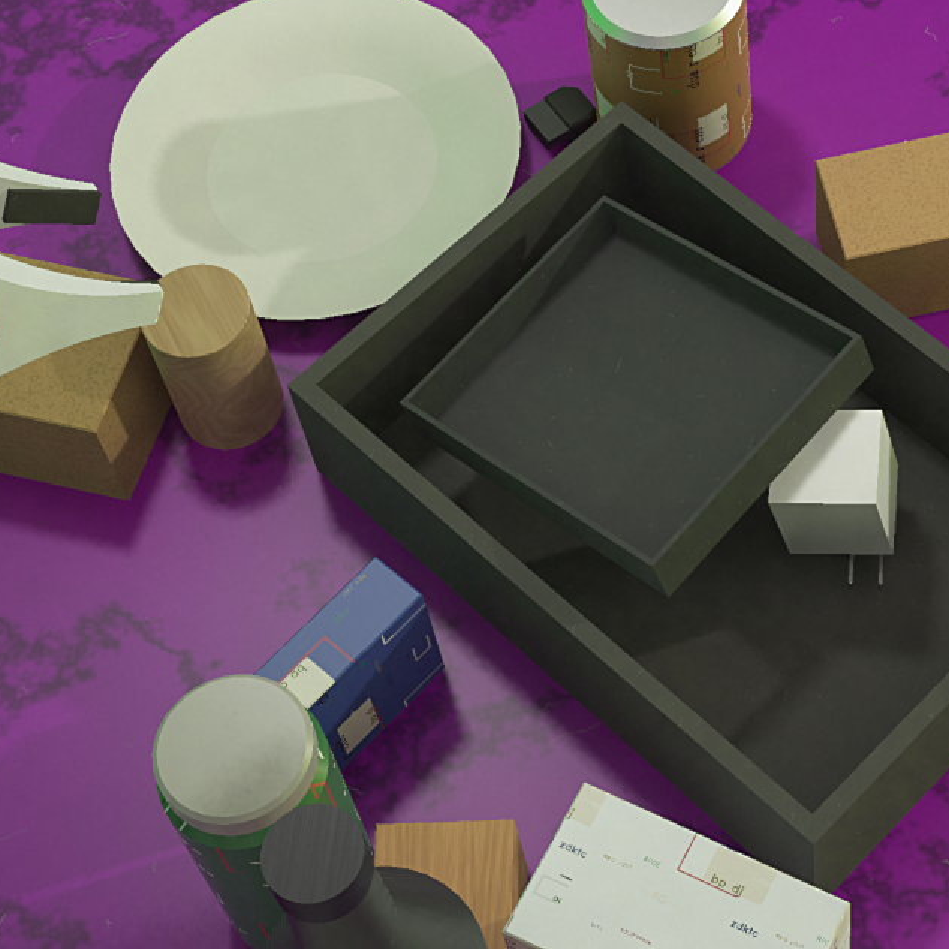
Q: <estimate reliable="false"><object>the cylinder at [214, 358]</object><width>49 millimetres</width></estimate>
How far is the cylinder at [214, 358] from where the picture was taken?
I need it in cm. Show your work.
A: Actual size ≈ 4.5 cm
Edges: (162, 377), (262, 337)
Size in the image = √((262 − 162)² + (377 − 337)²) = 108 px
Focal length ≈ 2610 px
Distance from the camera = focal length × actual size / size in the image = 2610 × 4.5 / 108 = 108.8 cm
